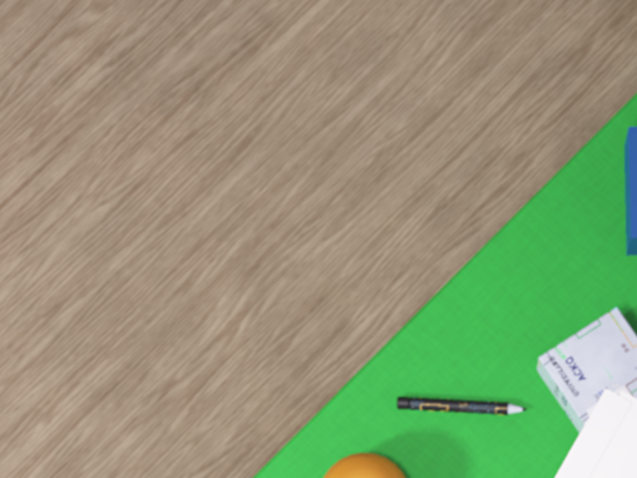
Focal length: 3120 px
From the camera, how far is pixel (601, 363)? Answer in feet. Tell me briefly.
The depth of pixel (601, 363) is 7 feet.
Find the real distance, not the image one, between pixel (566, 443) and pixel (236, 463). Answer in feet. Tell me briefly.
The Euclidean distance from pixel (566, 443) to pixel (236, 463) measures 3 feet.
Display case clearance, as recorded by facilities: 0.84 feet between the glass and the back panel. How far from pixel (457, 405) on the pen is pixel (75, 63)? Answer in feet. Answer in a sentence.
Taking depth into account, pixel (457, 405) on the pen and pixel (75, 63) are 3 feet apart.
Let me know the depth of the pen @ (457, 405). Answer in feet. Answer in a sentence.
Along the camera's viewing axis, the pen @ (457, 405) is 7 feet out.
